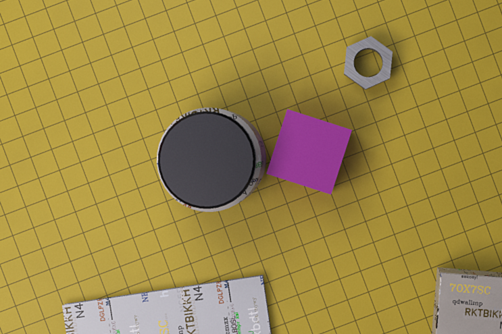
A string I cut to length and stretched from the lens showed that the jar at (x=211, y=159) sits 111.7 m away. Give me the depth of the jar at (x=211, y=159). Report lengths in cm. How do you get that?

111.7 m can't be right, so I'll go by the picture.
Physical size ≈ 8.8 cm
Endpoints: (157, 159), (265, 159)
Size in pixels = 265 − 157 = 108 px
Focal length ≈ 1410 px
Depth = focal length × physical size / size in pixels = 1410 × 8.8 / 108 = 114.9 cm
